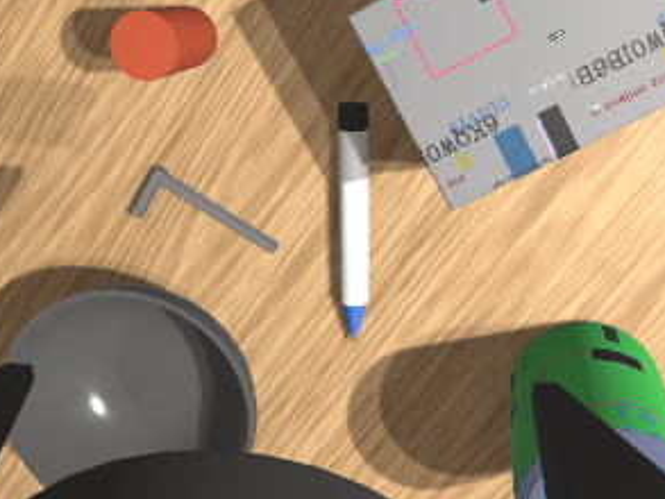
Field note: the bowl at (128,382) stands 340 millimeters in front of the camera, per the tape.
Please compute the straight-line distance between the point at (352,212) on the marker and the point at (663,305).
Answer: The segment joining the point at (352,212) on the marker and the point at (663,305) has a length of 114 millimeters.
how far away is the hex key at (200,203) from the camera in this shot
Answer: The range from the camera to the hex key at (200,203) is 310 millimeters.
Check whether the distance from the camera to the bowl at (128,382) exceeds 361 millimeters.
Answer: nope
